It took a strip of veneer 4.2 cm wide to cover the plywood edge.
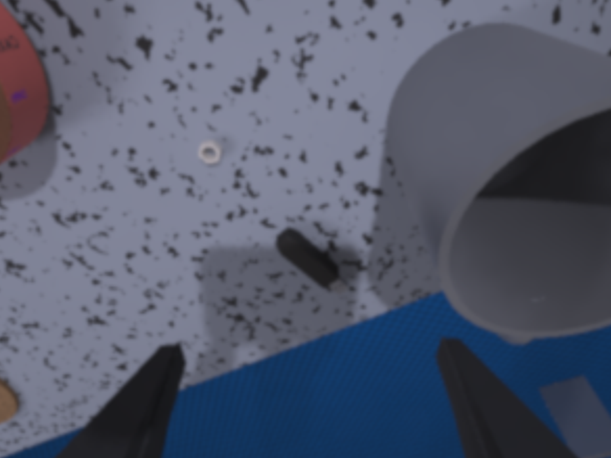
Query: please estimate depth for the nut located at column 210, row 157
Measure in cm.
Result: 19 cm
